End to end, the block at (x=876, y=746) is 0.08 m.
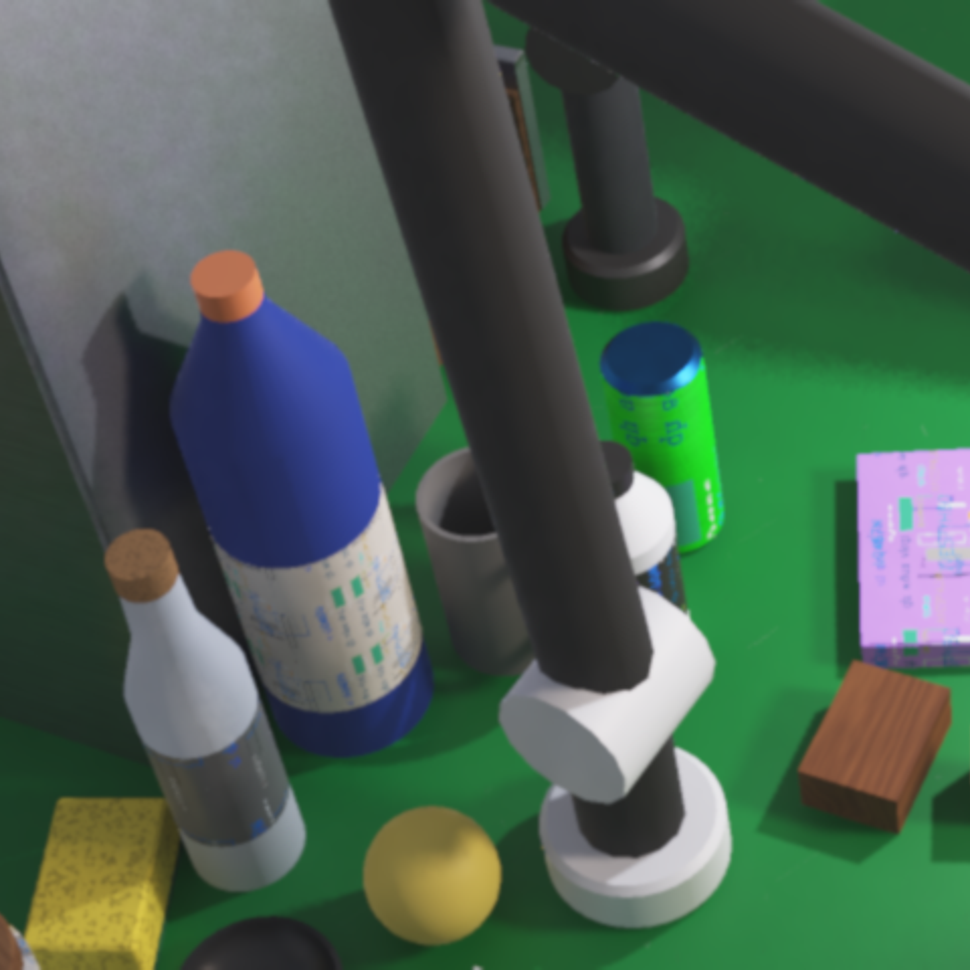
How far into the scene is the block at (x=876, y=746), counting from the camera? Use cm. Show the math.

Physical span ≈ 8.0 cm (from the question)
Edges: (842, 816), (908, 675)
Span in pixels = √((908 − 842)² + (816 − 675)²) = 156 px
Focal length ≈ 2740 px
Distance from the camera = focal length × physical span / span in pixels = 2740 × 8.0 / 156 = 140.5 cm
